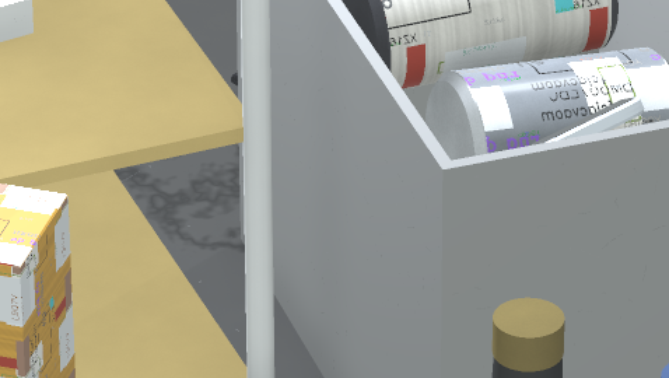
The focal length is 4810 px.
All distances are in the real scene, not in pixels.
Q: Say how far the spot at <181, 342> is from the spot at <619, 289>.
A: 0.29 m.
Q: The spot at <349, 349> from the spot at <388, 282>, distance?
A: 0.09 m.
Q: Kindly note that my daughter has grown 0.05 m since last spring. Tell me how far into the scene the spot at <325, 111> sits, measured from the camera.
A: 2.29 m.
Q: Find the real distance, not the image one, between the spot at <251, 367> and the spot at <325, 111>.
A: 0.14 m.
